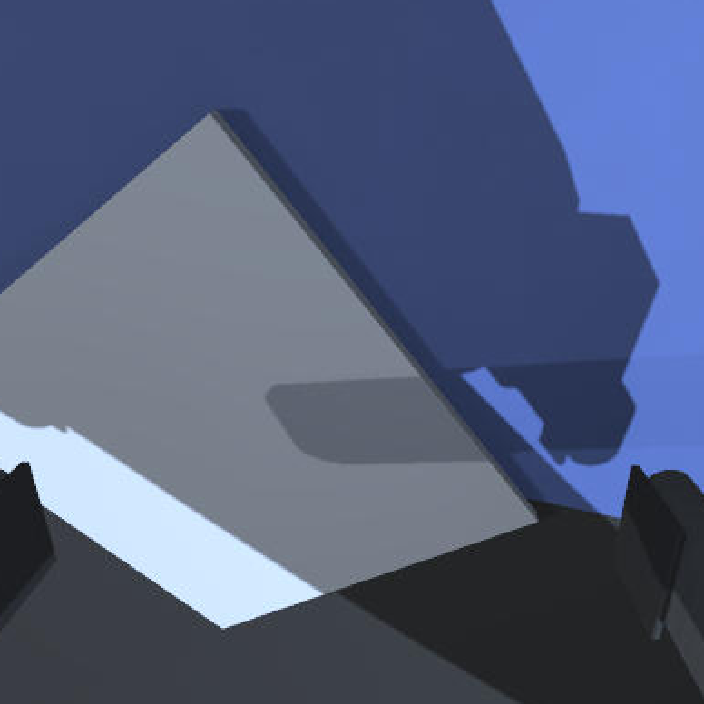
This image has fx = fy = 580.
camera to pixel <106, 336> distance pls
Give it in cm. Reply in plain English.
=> That's 11.4 centimeters.
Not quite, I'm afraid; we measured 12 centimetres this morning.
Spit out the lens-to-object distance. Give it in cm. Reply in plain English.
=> According to the information above, 12 centimeters.
